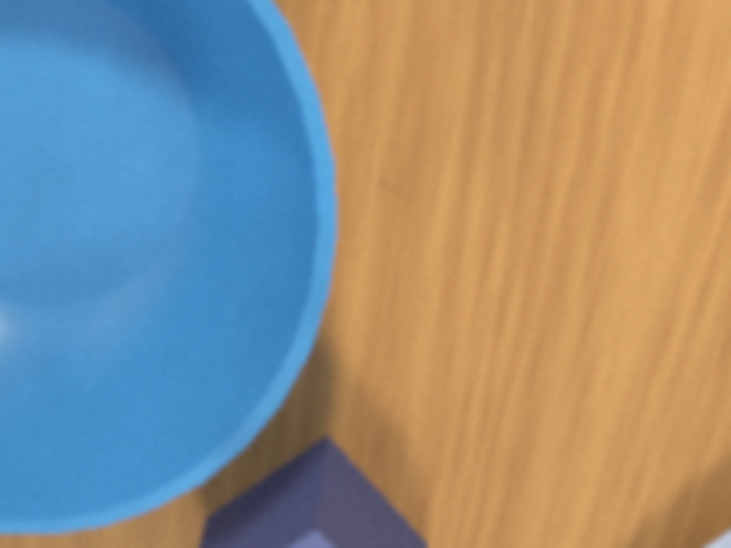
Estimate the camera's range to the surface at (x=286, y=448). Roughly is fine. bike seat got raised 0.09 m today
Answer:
0.24 m
